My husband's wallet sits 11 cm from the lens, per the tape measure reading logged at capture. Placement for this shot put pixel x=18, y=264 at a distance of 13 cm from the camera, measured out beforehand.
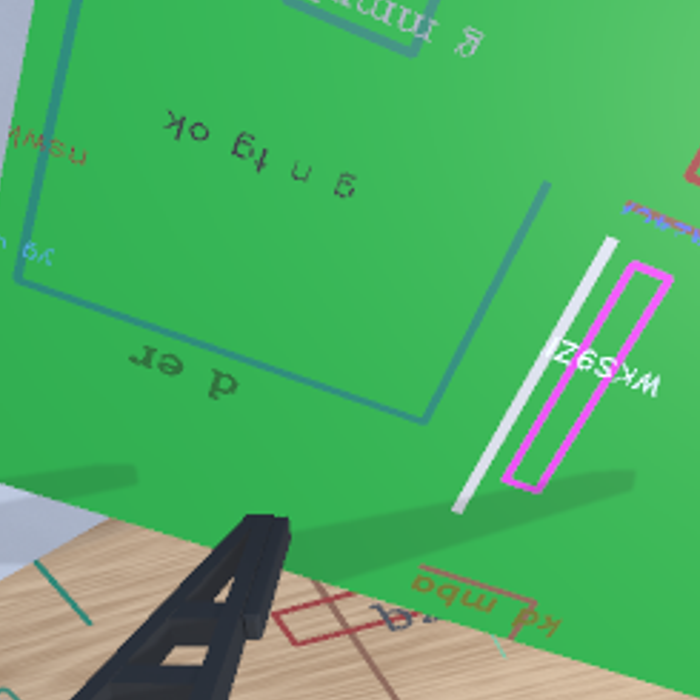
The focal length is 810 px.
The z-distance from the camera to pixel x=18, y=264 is 13 cm.
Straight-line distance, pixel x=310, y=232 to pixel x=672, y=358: 5.9 cm.
